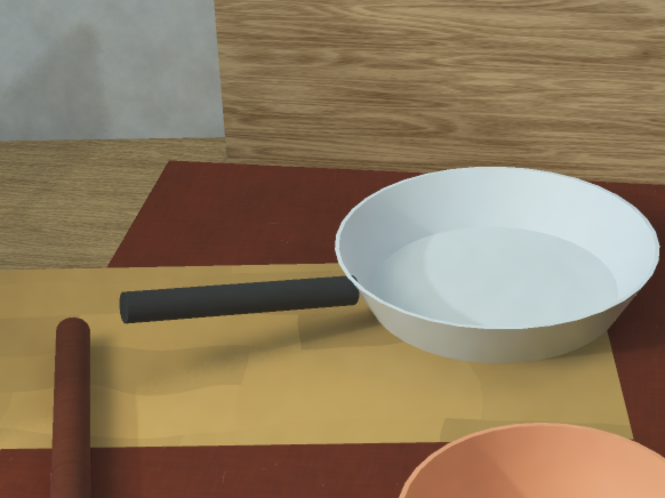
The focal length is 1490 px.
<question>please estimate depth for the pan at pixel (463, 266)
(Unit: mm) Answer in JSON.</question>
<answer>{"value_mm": 1158}</answer>
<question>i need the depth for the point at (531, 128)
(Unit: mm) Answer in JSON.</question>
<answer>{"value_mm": 1523}</answer>
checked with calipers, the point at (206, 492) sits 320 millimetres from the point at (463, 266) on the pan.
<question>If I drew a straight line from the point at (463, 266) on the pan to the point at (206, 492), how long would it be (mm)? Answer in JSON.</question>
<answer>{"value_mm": 320}</answer>
